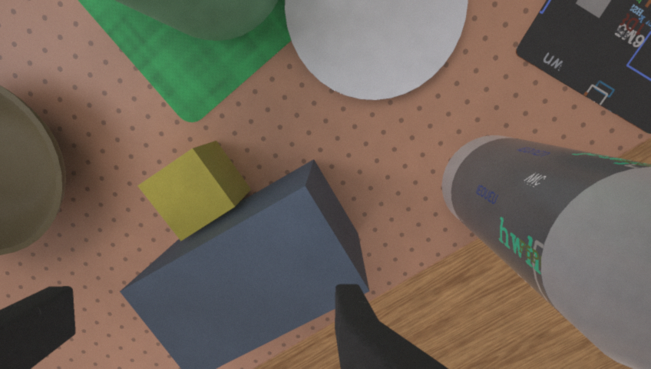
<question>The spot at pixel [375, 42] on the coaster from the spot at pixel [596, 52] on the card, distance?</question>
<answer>10.9 centimeters</answer>
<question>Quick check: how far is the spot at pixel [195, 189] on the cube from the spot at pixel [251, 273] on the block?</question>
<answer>5 centimeters</answer>
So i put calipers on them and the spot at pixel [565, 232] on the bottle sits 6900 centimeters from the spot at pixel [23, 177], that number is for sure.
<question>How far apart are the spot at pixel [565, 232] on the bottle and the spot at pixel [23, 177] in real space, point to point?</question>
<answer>That 6900 centimeters doesn't fit this picture. I'd estimate 24.6 centimeters.</answer>
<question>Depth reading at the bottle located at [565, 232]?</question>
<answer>8.9 centimeters</answer>
